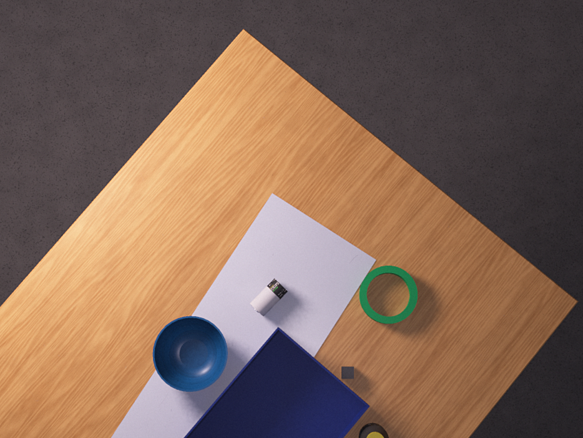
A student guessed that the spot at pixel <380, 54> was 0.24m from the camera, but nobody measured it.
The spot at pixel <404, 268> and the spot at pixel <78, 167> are 1.29m apart.
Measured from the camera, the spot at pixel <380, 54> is 2.81m away.
